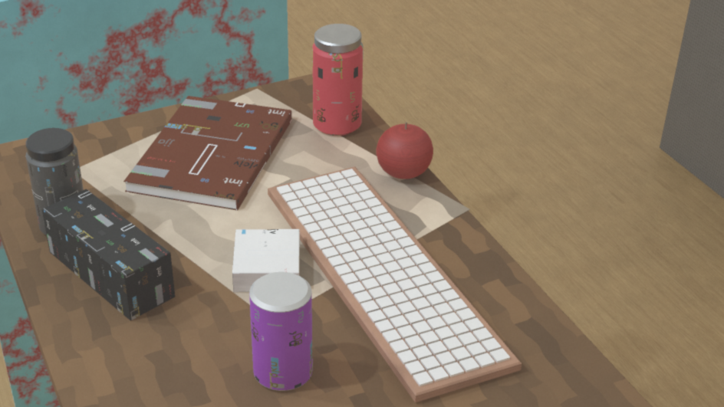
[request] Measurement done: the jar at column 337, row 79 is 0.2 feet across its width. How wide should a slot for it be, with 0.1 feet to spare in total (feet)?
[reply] 0.3 feet
